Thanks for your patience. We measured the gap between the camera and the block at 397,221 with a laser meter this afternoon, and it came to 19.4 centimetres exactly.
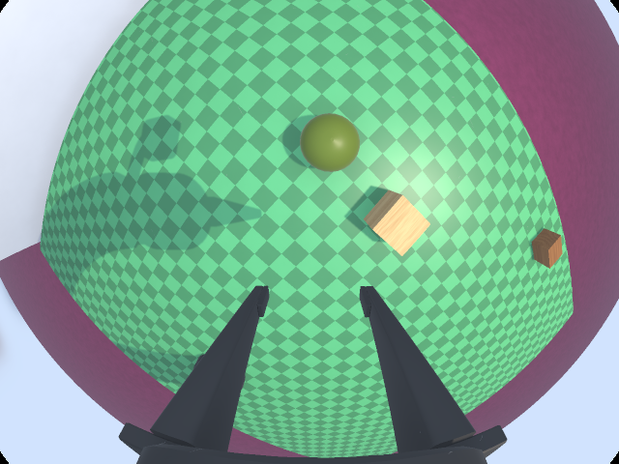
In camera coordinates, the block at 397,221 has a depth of 19.4 centimetres.
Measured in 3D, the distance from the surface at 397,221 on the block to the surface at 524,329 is 39 centimetres.
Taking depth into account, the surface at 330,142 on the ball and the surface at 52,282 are 236.4 centimetres apart.
